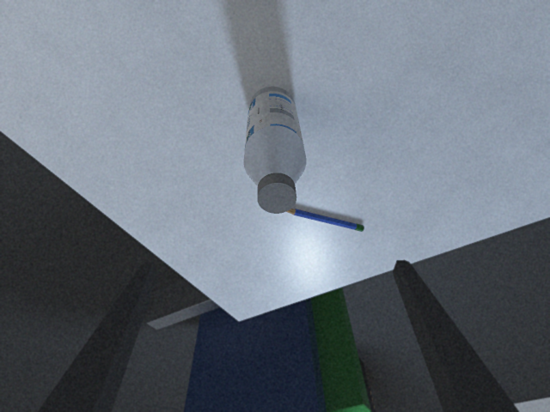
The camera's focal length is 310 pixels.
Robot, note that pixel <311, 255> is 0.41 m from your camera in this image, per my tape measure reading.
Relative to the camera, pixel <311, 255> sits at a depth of 0.41 m.
